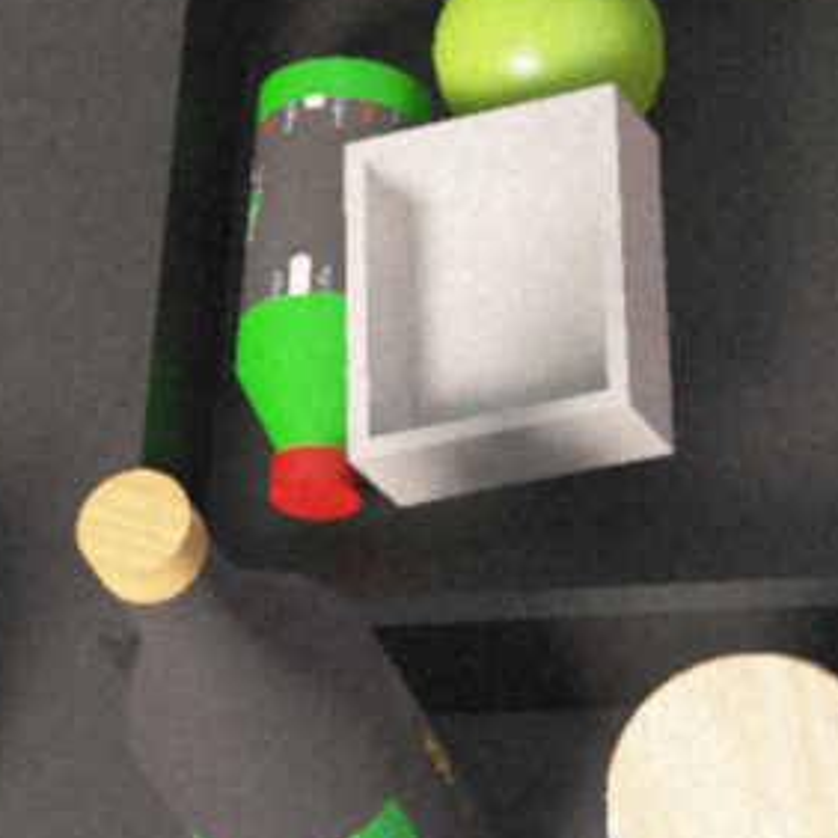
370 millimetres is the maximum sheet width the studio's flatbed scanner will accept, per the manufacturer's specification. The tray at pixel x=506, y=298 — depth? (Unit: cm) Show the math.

Physical size ~ 10.2 cm
Endpoints: (349, 302), (664, 286)
Apparent size = sqrt((664 - 349)**2 + (302 - 286)**2) = 315 px
Focal length ~ 4140 px
Depth = focal length * physical size / apparent size = 4140 * 10.2 / 315 = 134.1 cm
